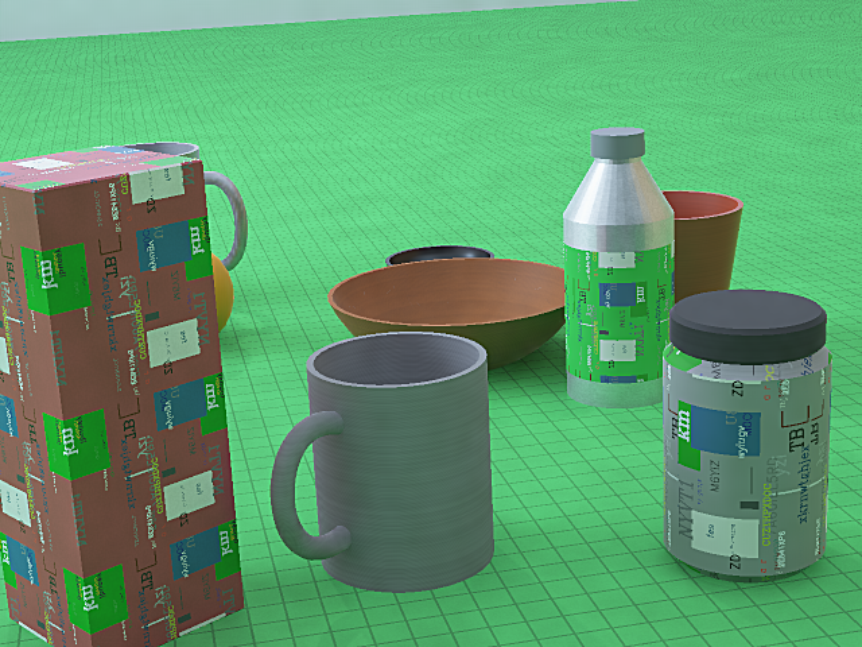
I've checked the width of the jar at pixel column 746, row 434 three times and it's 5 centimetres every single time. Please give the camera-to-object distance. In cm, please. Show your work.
Real size ≈ 5.0 cm (given)
Edge pixels: (663, 436), (829, 436)
Size in the image = 829 − 663 = 166 px
Focal length ≈ 1420 px
Distance = focal length × real size ÷ size in the image = 1420 × 5.0 ÷ 166 = 42.8 cm
